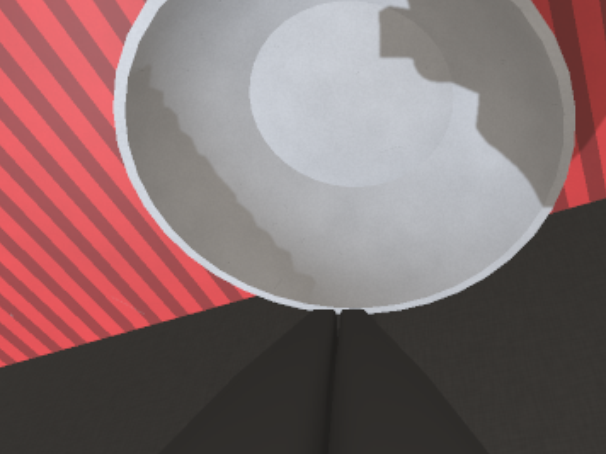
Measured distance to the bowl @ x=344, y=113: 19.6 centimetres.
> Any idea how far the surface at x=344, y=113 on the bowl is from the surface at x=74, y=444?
60.6 centimetres
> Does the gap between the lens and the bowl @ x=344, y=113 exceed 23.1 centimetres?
No
